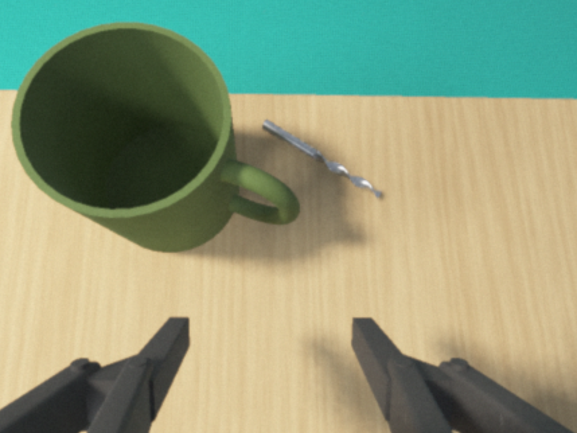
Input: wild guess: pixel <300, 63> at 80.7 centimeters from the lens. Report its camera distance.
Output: roughly 108.5 centimeters
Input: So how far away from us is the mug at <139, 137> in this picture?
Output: roughly 22.4 centimeters
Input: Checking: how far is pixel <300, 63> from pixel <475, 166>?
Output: roughly 94.1 centimeters
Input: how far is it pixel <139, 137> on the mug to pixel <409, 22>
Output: roughly 118 centimeters
